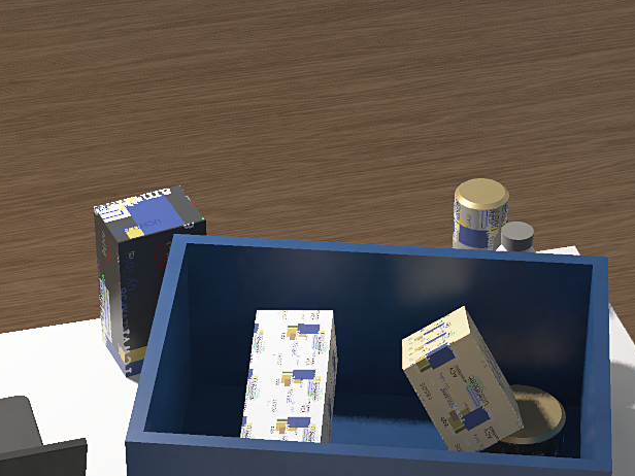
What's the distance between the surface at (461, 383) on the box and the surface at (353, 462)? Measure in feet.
0.4 ft
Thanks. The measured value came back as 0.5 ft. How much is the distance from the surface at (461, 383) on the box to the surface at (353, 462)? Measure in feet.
0.5 ft
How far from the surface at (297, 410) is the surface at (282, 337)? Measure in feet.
0.3 ft
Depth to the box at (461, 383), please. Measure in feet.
7.5 ft
